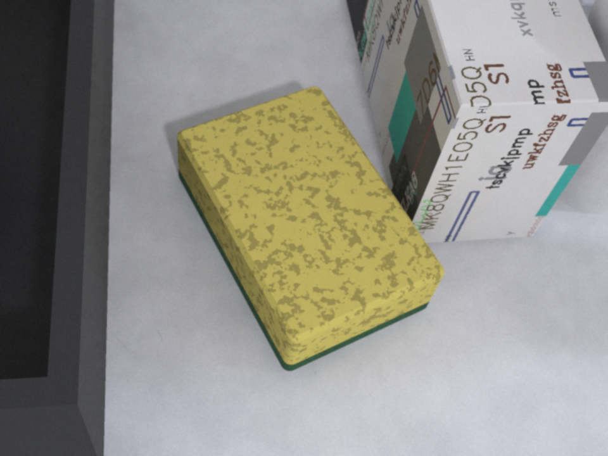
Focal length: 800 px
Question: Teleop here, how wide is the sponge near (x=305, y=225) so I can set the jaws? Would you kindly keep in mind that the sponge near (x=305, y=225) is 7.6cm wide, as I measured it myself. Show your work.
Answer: Real size ≈ 7.6 cm (given)
There's nothing to calculate: the width is 7.6 cm.
